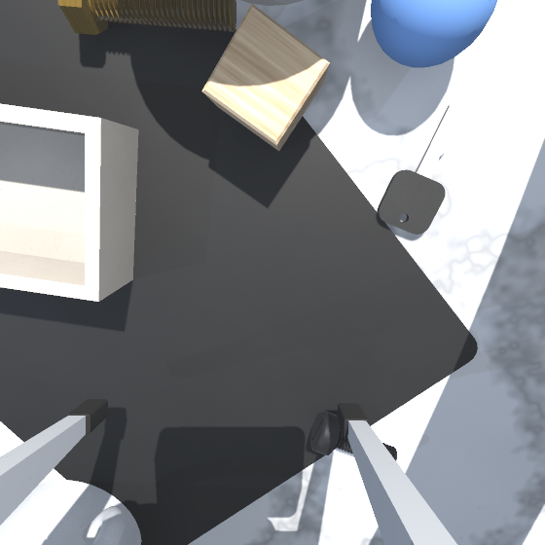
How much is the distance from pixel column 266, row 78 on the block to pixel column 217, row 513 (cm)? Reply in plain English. Somewhere around 22 centimeters.
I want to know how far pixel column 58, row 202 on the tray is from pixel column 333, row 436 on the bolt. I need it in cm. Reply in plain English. Roughly 16 centimeters in a straight line.
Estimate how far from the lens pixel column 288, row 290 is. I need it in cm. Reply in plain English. Estimated at 17 centimeters.
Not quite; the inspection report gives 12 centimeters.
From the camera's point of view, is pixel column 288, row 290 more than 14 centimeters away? No.
